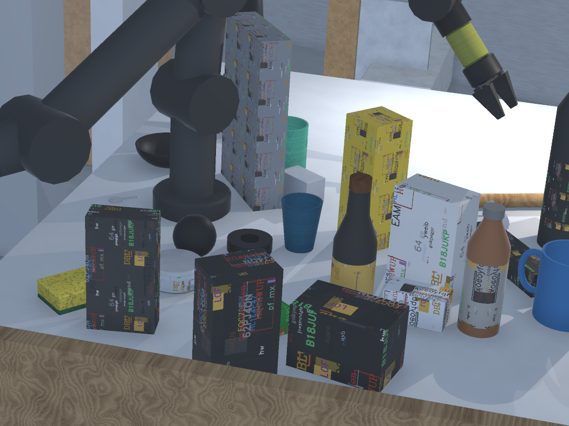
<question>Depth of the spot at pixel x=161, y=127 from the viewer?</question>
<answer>94.2 inches</answer>
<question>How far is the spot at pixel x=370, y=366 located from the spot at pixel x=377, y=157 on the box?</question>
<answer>16.5 inches</answer>
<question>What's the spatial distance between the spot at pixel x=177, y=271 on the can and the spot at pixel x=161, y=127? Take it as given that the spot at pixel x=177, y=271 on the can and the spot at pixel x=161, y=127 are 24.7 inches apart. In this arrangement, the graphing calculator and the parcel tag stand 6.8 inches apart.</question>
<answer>24.7 inches</answer>
